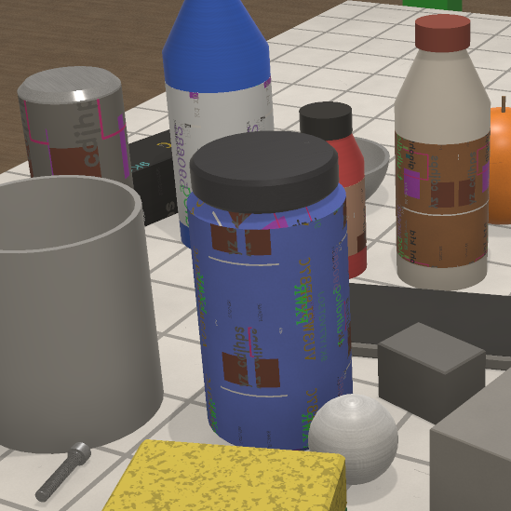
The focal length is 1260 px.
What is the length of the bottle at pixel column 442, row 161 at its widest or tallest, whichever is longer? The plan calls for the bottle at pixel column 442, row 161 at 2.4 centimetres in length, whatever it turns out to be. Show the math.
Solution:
Depth: about 70.0 cm
Opposite edges: (442, 14), (442, 289)
Size in the image = 289 - 14 = 275 px
Actual size = depth * size in the image / focal length = 70.0 * 275 / 1260 = 15.3 cm
